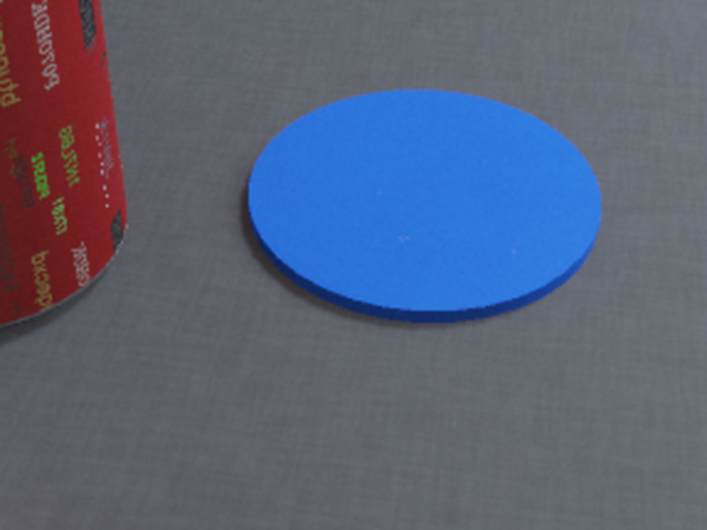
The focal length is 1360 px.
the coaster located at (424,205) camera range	347 mm
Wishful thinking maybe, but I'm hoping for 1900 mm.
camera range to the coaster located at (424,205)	347 mm
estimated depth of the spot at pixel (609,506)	280 mm
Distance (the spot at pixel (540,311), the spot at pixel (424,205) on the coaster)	44 mm
